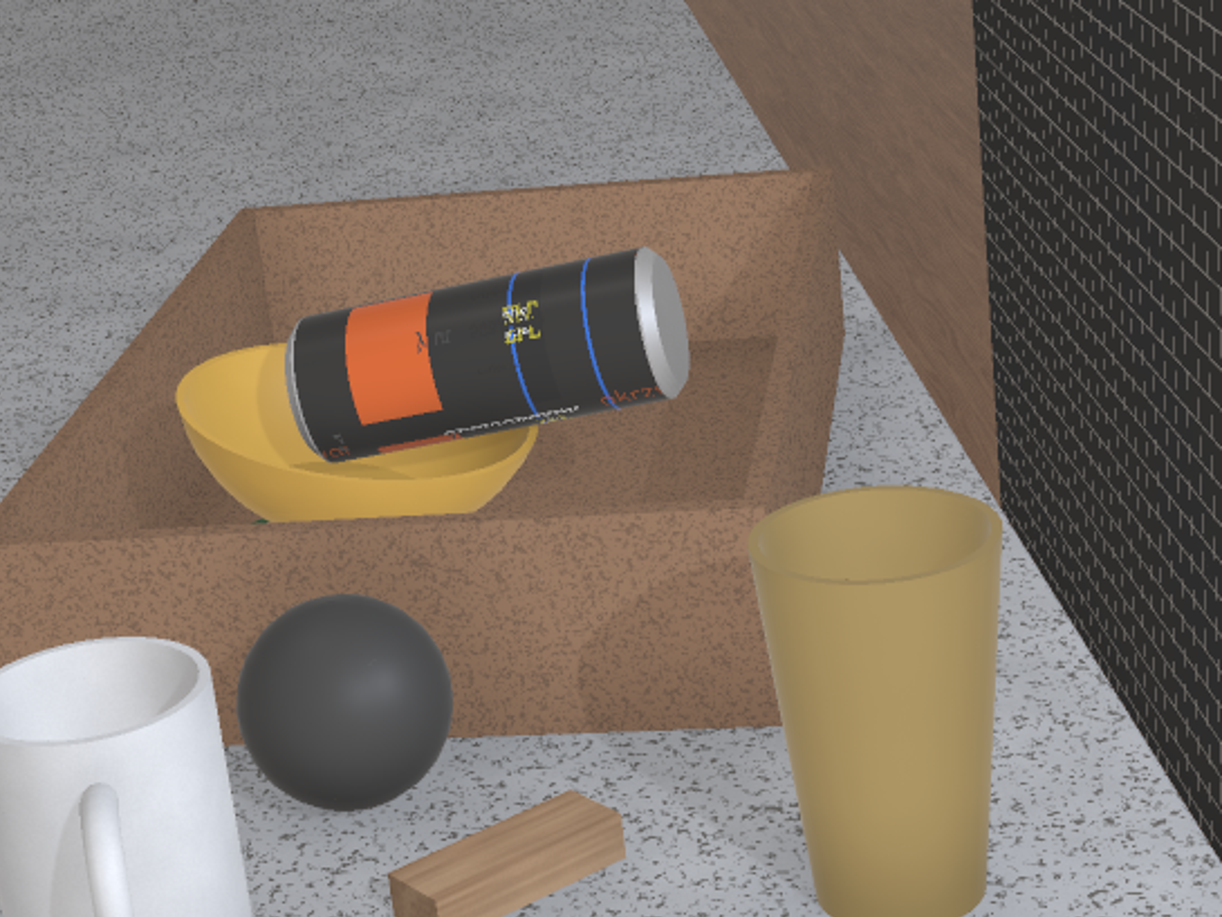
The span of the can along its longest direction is 14 centimeters.
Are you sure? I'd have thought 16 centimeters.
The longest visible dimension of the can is 14 centimeters.
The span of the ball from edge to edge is 7 centimeters.
